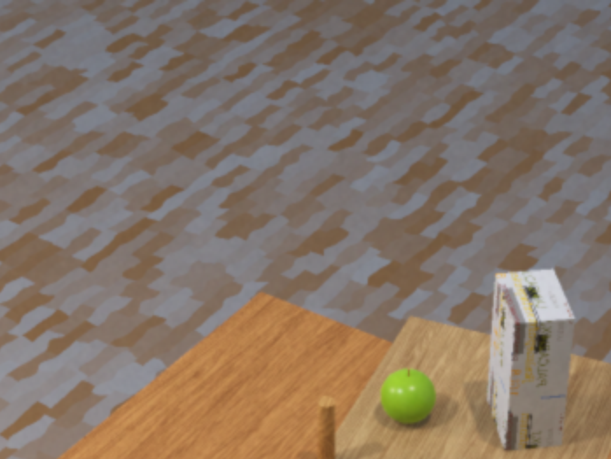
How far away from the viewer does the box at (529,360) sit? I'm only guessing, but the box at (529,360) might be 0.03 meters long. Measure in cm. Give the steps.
True span ≈ 20.2 cm
Endpoints: (524, 447), (536, 270)
Apparent span = √((536 - 524)² + (447 - 270)²) = 177 px
Focal length ≈ 1690 px
Distance = focal length × true span / apparent span = 1690 × 20.2 / 177 = 192.9 cm
